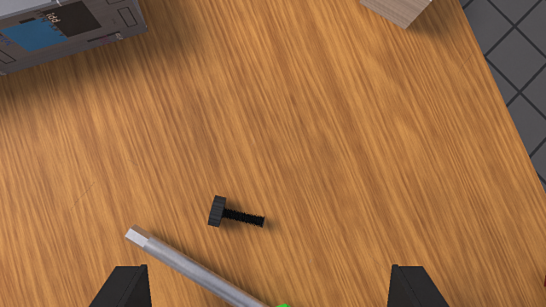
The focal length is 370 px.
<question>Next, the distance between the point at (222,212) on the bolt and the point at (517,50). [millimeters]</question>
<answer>188</answer>
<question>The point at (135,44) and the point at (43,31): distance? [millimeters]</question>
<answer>41</answer>
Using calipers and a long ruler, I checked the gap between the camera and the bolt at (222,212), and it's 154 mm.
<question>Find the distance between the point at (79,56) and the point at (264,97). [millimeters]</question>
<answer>87</answer>
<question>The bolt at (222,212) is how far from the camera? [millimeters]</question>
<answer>154</answer>
